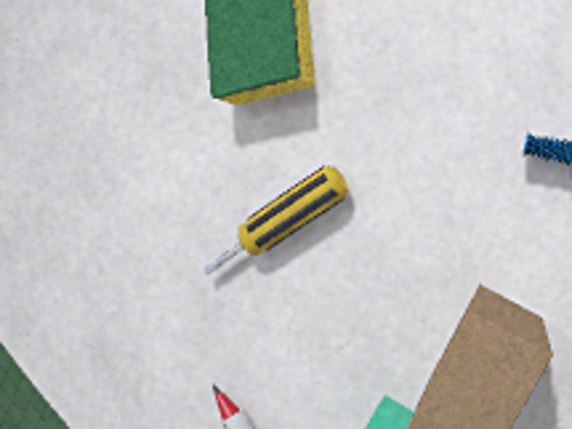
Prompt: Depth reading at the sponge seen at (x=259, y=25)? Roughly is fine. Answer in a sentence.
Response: Its depth is about 36 cm.

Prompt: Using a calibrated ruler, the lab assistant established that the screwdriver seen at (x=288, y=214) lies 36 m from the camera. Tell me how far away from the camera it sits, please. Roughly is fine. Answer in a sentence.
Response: I think there's been a mix-up: it looks like 36 cm, not 36 m.

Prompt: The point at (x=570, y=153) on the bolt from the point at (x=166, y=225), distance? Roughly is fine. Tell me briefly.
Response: Approximately 27 cm.

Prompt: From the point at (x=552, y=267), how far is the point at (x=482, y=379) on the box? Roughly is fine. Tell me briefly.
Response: 11 cm

